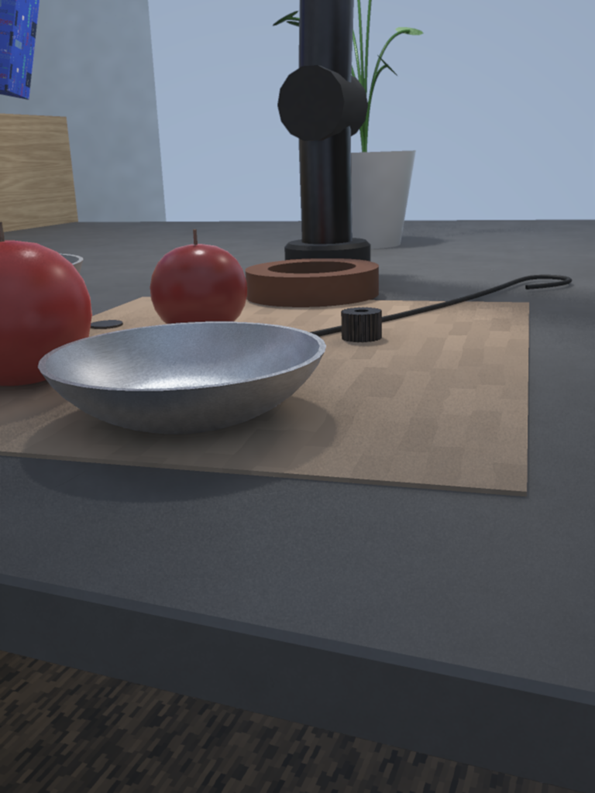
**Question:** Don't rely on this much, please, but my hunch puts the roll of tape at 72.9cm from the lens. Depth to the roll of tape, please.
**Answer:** 62cm

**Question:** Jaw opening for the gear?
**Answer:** 2.6cm

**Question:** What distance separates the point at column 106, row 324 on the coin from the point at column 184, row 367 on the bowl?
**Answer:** 18.3cm

